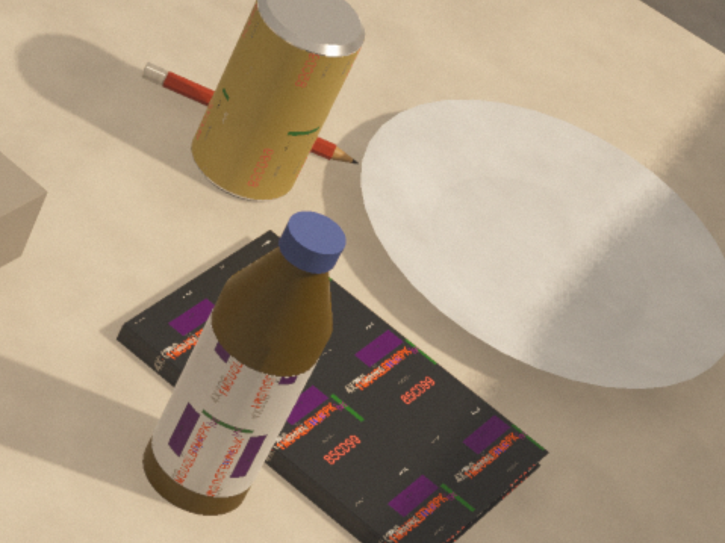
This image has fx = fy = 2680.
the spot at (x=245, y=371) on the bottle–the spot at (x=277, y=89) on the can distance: 0.26 m.
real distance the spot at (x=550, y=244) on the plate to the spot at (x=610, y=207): 0.07 m.
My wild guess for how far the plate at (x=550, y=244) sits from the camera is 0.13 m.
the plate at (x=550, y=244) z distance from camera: 1.66 m.
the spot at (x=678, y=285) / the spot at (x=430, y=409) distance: 0.25 m.
